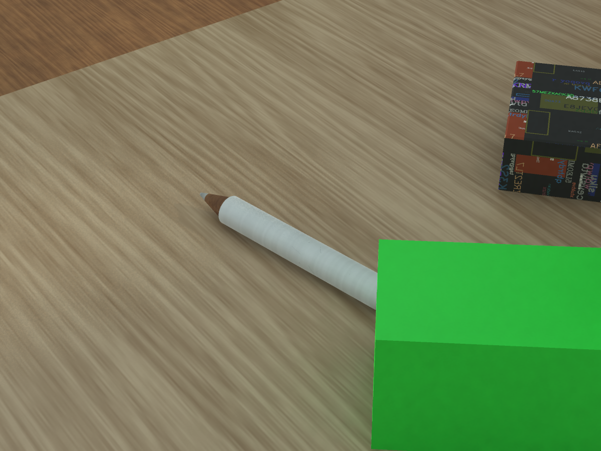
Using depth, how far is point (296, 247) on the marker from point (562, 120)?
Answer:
They're about 138 millimeters apart.
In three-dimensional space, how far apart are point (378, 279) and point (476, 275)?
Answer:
roughly 33 millimeters
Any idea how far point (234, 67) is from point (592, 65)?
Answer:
Roughly 194 millimeters in a straight line.
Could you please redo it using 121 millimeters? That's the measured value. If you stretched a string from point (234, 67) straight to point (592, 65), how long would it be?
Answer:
121 millimeters, going by the figure you gave.
